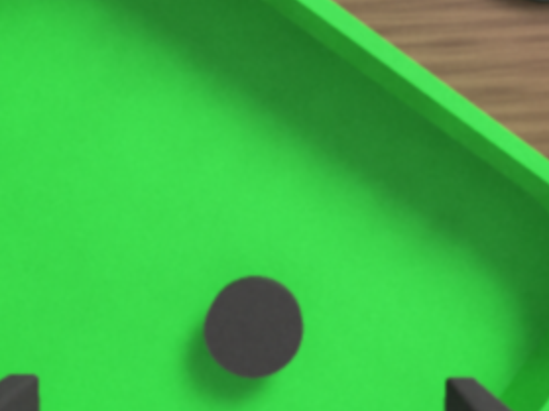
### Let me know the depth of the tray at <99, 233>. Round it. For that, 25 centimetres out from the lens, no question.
The depth is 25 centimetres.

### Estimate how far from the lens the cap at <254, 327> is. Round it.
The depth is 24 centimetres.

